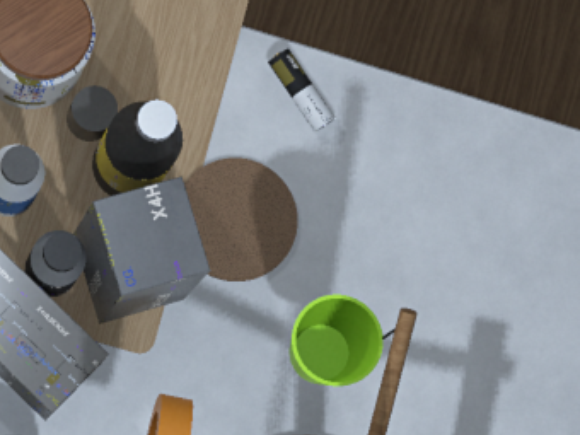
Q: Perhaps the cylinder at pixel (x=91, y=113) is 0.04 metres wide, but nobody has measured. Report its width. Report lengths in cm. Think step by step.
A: Distance from the camera ≈ 324.5 cm
Endpoints: (72, 101), (108, 123)
Span in pixels = √((108 − 72)² + (123 − 101)²) = 42 px
Focal length ≈ 4000 px
Actual span = distance from the camera × span in pixels / focal length = 324.5 × 42 / 4000 = 3.4 cm
